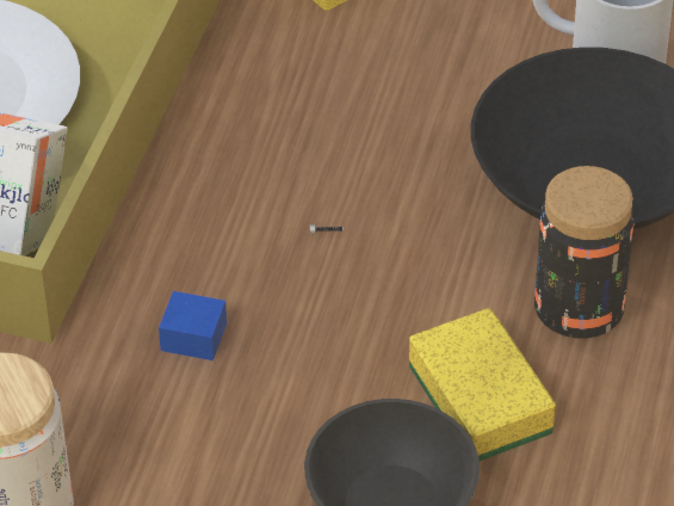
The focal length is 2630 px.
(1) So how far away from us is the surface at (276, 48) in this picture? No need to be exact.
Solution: About 7ft
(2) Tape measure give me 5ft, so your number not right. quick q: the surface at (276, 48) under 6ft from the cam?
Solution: Yes
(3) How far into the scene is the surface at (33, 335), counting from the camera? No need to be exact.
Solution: About 5ft
